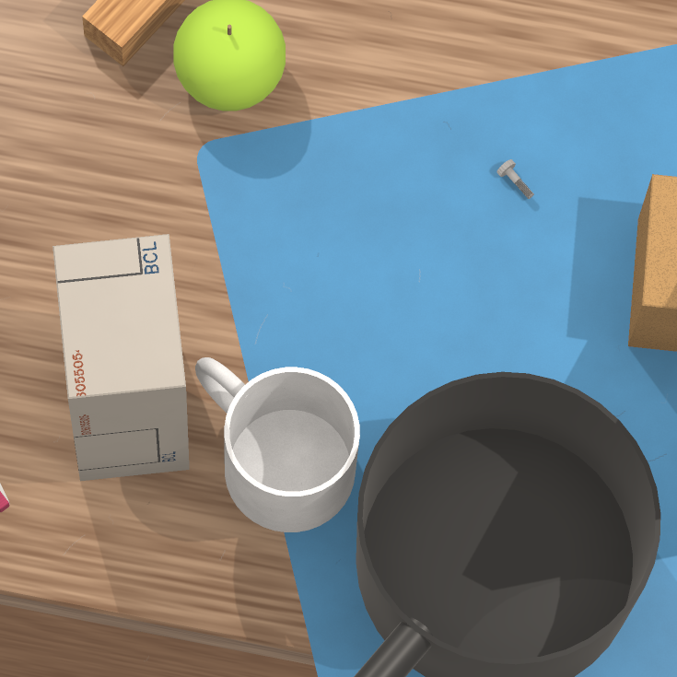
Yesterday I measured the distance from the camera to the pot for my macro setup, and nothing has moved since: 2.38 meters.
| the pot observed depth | 2.38 meters |
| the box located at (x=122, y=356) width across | 0.08 meters |
